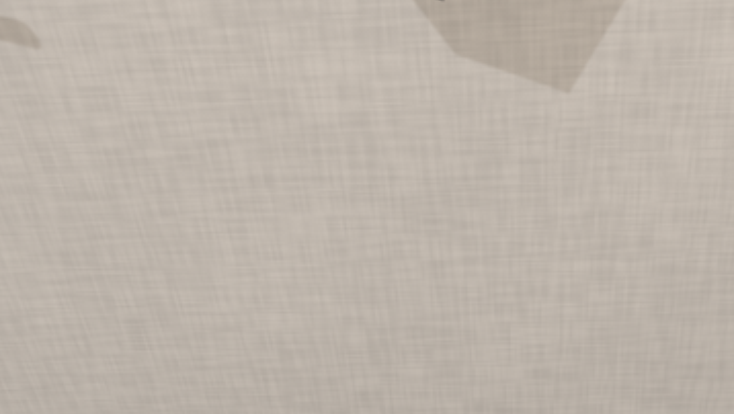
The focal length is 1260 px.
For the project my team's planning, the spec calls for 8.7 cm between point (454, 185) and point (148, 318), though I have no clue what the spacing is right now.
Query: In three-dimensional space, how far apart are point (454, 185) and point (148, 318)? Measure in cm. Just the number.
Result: 9.1
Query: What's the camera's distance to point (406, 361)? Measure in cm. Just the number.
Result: 33.4
